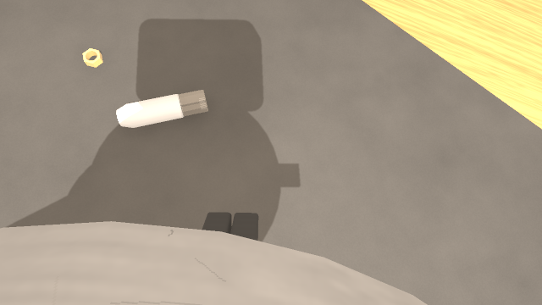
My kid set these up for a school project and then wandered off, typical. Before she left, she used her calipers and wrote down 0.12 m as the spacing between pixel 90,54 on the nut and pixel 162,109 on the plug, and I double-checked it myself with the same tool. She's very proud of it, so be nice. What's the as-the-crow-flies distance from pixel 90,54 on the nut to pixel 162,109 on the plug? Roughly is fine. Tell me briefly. Straight line: 0.12 m.
